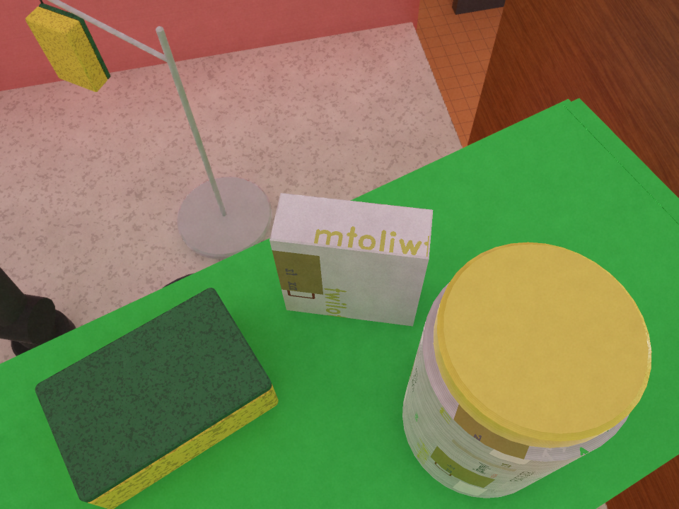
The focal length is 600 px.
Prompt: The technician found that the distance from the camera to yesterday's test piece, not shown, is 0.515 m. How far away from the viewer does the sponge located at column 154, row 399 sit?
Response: approx. 0.293 m

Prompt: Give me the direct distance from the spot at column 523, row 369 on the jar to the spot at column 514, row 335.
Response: approx. 0.012 m

